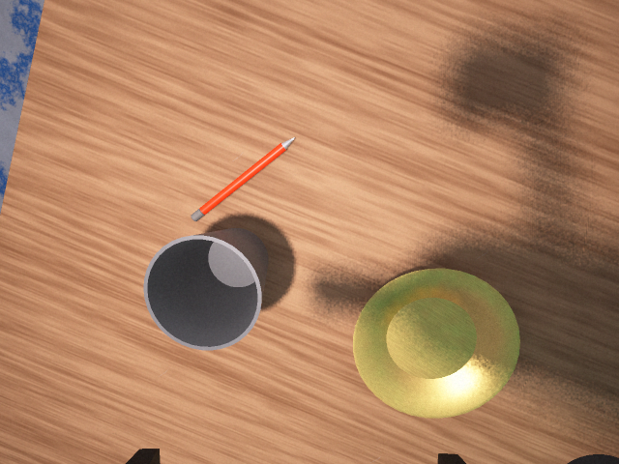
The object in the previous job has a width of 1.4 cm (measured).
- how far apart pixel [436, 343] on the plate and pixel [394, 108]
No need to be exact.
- about 23 cm
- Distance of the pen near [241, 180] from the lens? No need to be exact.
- about 36 cm
